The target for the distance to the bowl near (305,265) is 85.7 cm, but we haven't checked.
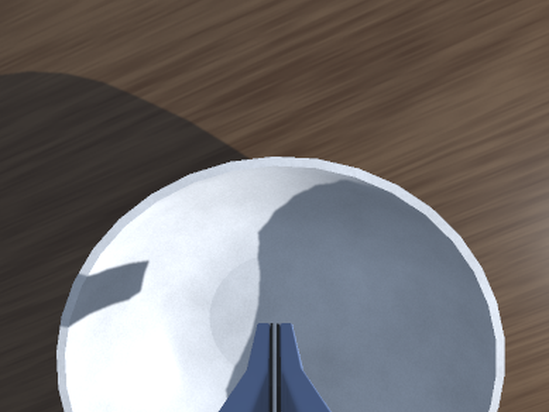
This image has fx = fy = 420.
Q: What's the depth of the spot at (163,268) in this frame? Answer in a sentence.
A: The range from the camera to the spot at (163,268) is 17.8 cm.
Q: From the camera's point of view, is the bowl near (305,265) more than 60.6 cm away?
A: No.
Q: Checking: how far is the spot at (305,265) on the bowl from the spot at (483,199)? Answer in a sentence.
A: Measured point to point, the spot at (305,265) on the bowl and the spot at (483,199) are 8.6 cm apart.
